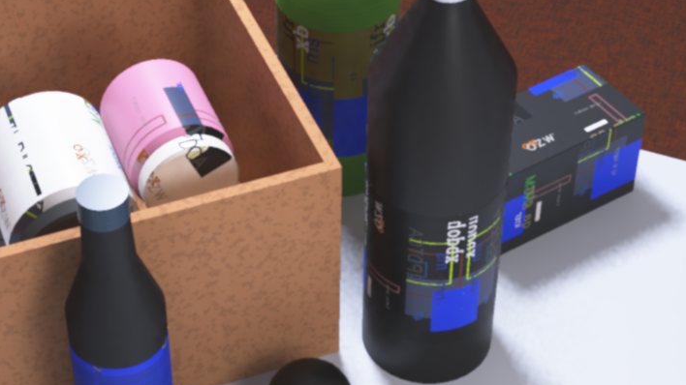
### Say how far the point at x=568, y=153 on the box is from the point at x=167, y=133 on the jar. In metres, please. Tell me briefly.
About 0.299 m, straight-line.

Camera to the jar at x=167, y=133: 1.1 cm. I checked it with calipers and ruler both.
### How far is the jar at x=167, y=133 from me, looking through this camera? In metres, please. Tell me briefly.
About 1.1 m, going by the photo. Is 1.1 cm a typo?

